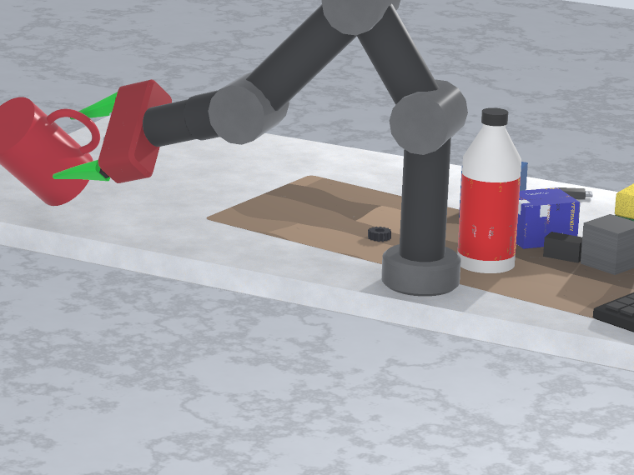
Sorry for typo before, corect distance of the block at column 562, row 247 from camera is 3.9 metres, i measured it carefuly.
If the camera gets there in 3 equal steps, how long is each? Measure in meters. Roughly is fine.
1.3 metres.
